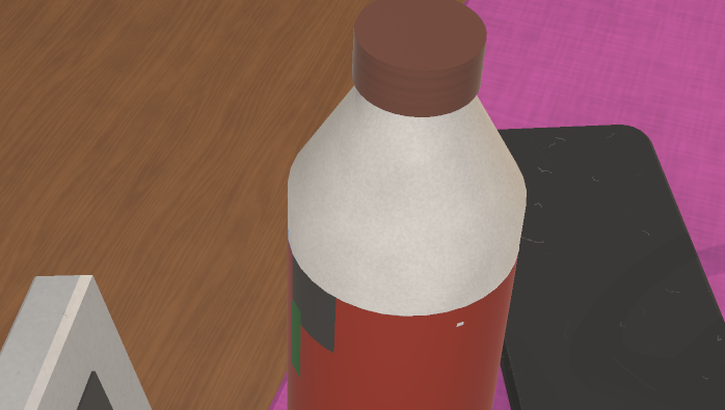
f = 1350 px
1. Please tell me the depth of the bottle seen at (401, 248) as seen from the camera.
roughly 315 mm
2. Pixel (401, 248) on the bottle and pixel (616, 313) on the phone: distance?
roughly 152 mm
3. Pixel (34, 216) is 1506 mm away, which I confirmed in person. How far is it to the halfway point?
753 mm
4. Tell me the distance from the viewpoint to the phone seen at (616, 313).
roughly 445 mm
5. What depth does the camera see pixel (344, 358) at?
roughly 343 mm
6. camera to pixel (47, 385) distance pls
roughly 158 mm
